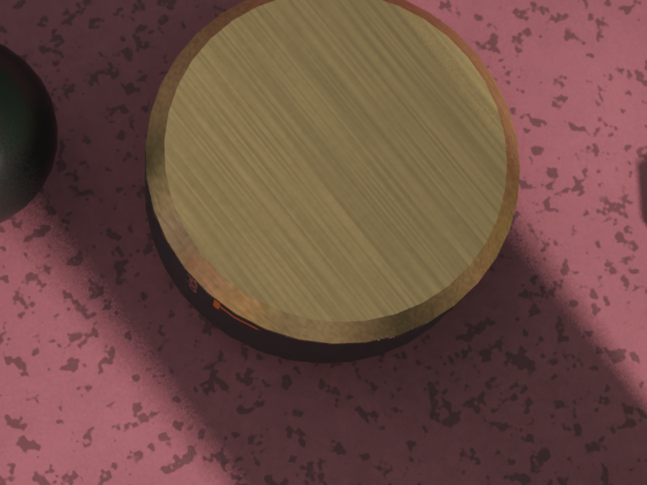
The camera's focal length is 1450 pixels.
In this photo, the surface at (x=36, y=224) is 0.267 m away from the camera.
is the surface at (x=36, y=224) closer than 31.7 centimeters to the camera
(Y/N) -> Y.
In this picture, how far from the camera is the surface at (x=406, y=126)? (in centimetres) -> 25.2
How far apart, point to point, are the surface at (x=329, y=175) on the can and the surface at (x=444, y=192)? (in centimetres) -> 2
